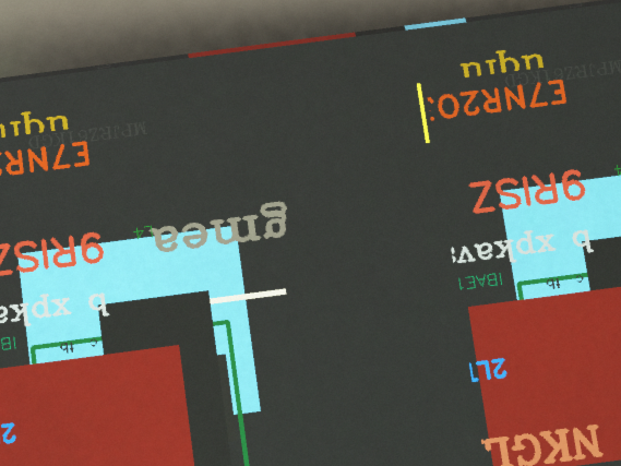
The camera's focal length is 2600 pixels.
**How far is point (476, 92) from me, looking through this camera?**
About 11.2in

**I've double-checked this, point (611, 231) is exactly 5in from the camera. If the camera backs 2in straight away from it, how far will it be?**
7in

